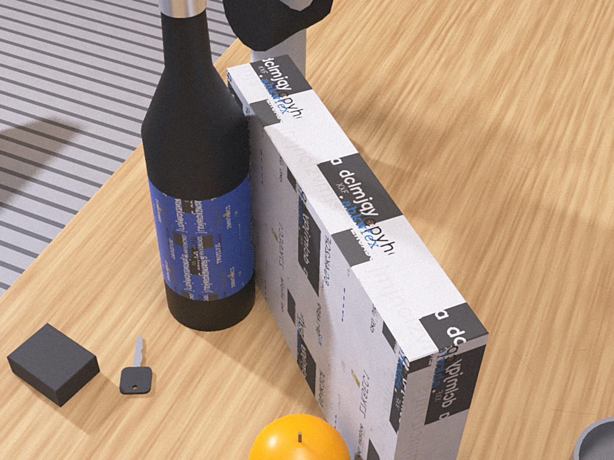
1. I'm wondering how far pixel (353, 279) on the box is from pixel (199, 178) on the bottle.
~14.9 centimeters
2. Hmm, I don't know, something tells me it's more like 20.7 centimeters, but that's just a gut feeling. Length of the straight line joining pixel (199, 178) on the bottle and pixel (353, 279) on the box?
~14.9 centimeters
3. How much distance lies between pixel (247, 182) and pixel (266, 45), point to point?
~17.4 centimeters
